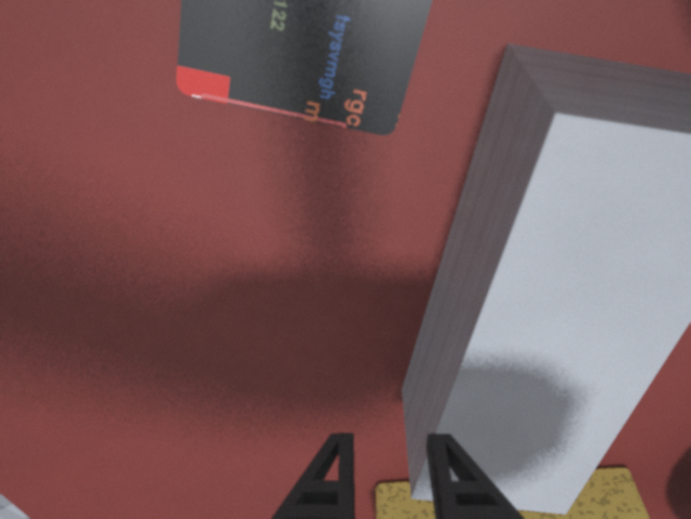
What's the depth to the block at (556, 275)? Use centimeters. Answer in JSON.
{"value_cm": 12.7}
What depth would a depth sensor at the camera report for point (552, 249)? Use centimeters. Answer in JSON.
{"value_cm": 12.3}
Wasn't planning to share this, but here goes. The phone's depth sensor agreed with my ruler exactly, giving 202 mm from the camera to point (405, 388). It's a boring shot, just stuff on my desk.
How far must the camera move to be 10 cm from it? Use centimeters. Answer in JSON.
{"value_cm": 10.2}
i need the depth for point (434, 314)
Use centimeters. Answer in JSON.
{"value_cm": 17.5}
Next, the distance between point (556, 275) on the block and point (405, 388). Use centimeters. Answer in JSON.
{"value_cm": 8.8}
